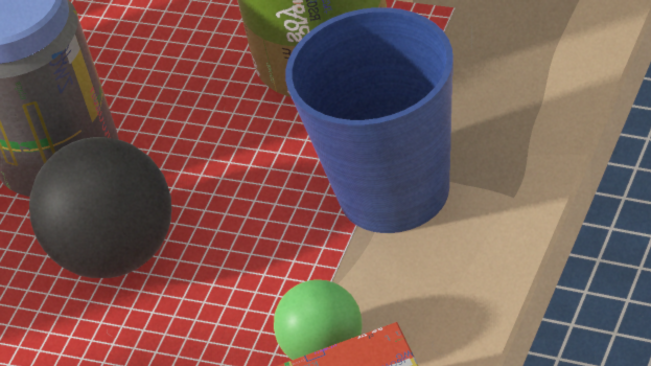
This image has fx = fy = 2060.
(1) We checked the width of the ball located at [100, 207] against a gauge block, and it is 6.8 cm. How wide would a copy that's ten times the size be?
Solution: 68 cm
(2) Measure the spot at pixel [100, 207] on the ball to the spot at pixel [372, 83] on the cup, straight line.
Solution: 15.2 cm
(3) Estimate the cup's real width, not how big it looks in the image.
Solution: 7.2 cm
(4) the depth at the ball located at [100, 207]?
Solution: 98.7 cm
